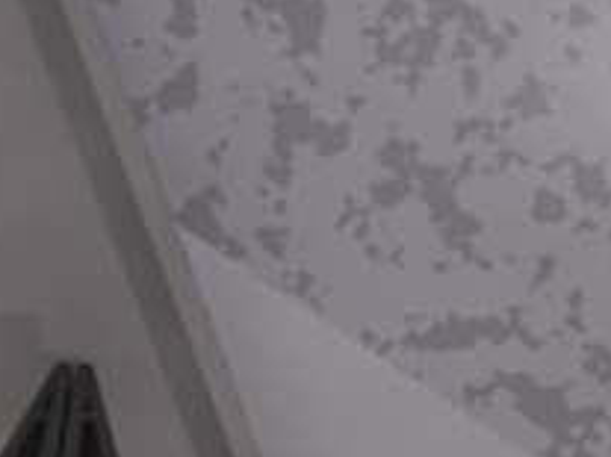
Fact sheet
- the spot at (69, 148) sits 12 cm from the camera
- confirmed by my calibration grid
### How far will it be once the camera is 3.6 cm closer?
8.4 cm

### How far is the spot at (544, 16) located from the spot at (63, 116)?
7.6 cm

